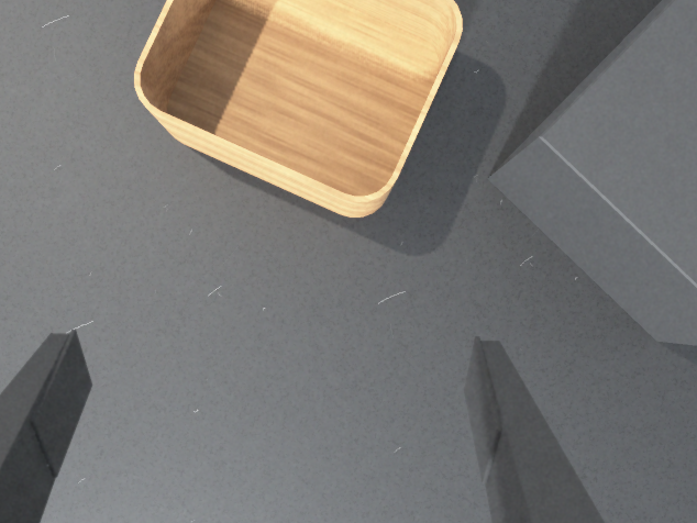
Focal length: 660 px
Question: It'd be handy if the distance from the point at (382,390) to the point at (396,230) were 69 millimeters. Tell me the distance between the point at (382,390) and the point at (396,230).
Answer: approx. 85 millimeters

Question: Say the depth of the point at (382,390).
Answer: approx. 346 millimeters

